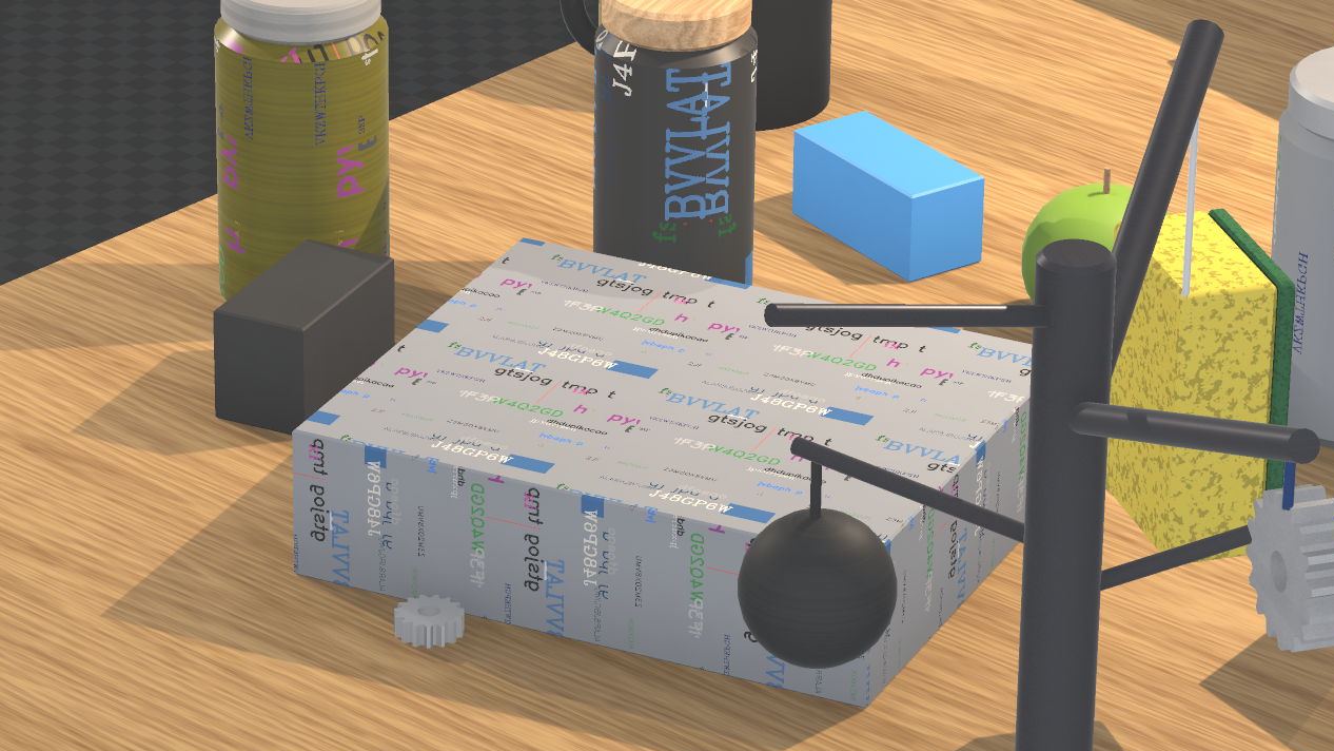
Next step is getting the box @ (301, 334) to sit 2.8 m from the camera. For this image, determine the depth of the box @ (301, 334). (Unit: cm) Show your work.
Physical span ≈ 8.6 cm
Edges: (215, 404), (387, 257)
Apparent span = sqrt((387 - 215)^2 + (404 - 257)^2) = 226 px
Focal length ≈ 6310 px
Depth = focal length * physical span / apparent span = 6310 * 8.6 / 226 = 240.1 cm
